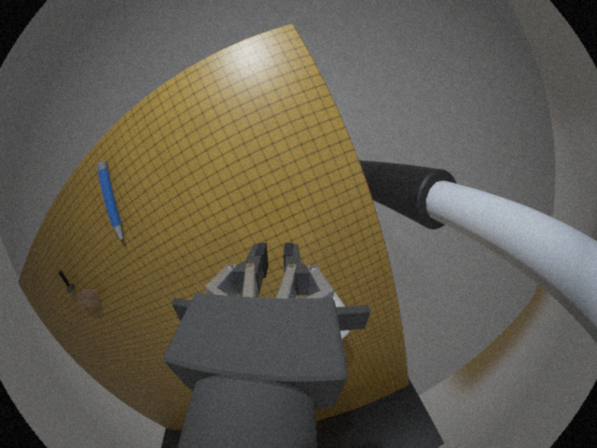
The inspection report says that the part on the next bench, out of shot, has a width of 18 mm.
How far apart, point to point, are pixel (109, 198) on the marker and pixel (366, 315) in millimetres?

about 324 mm

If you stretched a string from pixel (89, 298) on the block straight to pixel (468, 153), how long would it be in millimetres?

about 2159 mm

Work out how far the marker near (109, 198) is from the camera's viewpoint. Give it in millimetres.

about 202 mm

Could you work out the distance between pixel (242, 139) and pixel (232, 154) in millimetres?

about 20 mm

